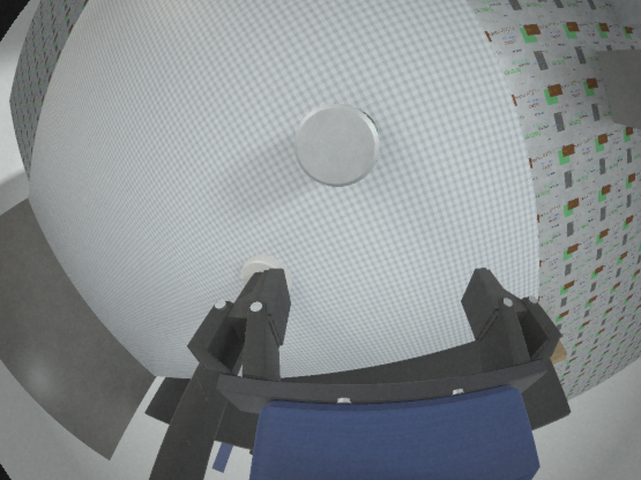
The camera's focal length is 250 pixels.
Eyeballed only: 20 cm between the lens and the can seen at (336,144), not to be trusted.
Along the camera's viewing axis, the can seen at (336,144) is 19.6 cm out.
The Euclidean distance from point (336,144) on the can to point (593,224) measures 186.8 cm.
